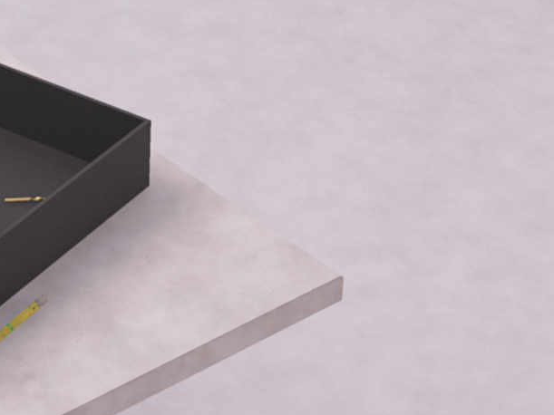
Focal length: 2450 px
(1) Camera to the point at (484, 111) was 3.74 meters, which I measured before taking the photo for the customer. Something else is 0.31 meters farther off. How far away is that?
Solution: 4.05 meters.
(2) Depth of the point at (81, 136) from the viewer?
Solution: 2.38 meters.
